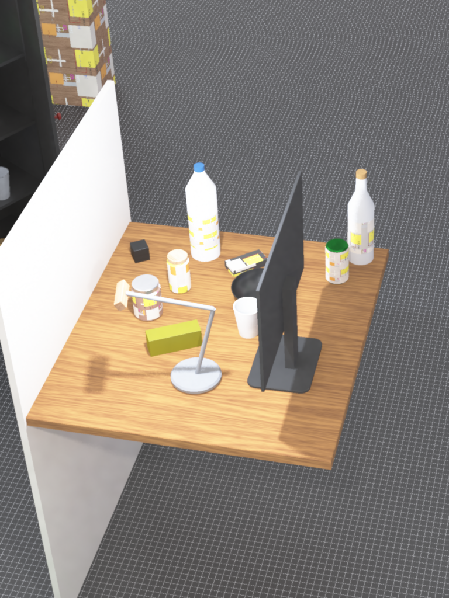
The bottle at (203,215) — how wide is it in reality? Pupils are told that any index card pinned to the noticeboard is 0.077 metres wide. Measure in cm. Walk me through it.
Distance ≈ 390.8 cm
Edge pixels: (188, 213), (217, 210)
Span in pixels = √((217 - 188)² + (213 - 210)²) = 29 px
Focal length ≈ 1340 px
True span = distance × span in pixels / focal length = 390.8 × 29 / 1340 = 8.5 cm
